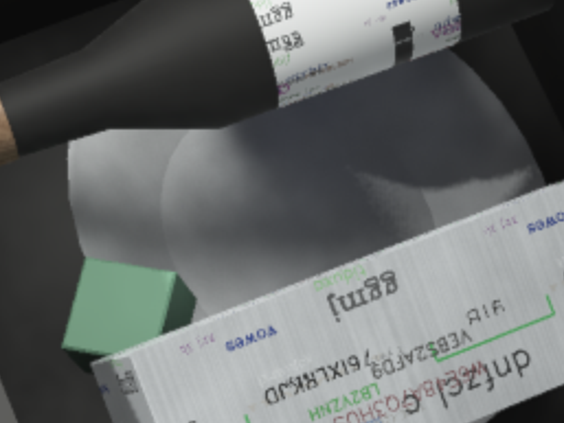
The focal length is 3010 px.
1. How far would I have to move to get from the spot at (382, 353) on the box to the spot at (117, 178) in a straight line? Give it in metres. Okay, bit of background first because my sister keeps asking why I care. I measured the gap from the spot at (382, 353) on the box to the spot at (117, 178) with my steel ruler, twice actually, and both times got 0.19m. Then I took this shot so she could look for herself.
0.19
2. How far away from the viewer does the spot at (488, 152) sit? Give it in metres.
1.324
